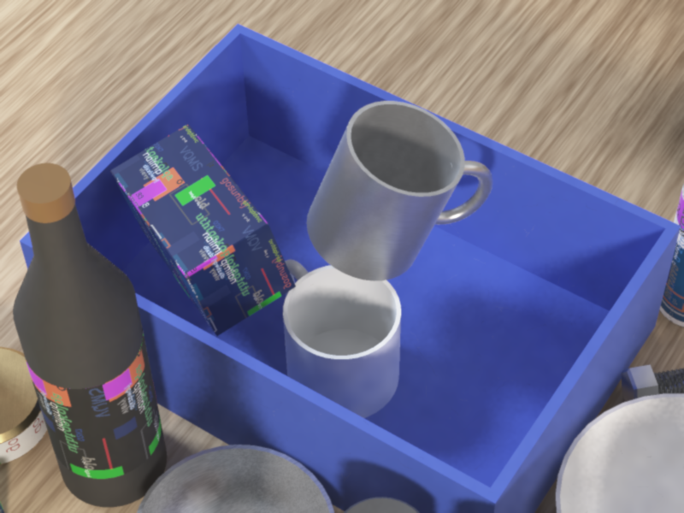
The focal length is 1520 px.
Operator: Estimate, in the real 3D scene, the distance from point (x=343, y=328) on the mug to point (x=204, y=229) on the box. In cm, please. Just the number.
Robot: 16.5
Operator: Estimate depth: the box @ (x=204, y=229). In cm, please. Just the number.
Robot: 103.1
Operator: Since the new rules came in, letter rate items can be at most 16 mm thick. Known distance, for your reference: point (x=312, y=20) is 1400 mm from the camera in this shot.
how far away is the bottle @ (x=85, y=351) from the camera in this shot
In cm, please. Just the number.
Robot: 93.9
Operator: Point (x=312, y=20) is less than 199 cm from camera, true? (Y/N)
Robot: Y.
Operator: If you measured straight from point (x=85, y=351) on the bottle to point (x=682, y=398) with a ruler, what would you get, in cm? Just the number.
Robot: 43.4
